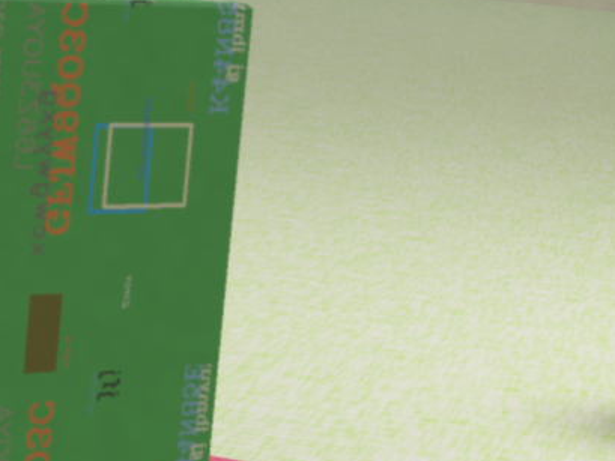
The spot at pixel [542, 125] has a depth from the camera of 238.7 cm.
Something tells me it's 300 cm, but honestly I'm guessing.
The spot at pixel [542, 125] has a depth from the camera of 238.7 cm.
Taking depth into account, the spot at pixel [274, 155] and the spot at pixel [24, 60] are 155.4 cm apart.
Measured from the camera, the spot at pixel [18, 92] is 44.7 cm away.
